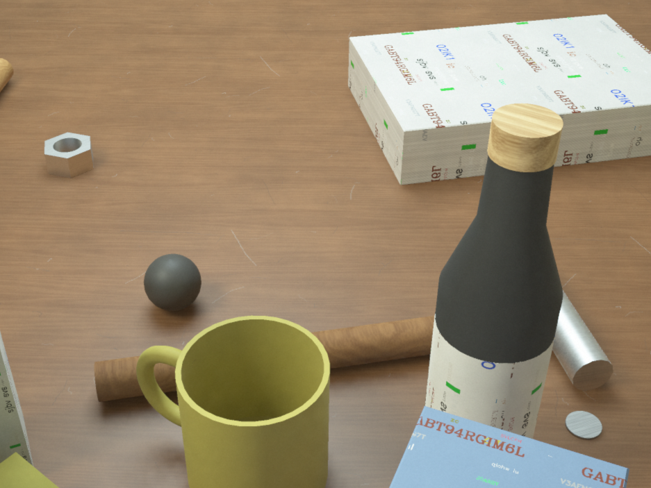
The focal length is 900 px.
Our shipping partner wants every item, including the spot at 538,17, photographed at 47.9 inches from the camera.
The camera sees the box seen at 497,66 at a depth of 32.5 inches.
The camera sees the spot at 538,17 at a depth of 41.3 inches.
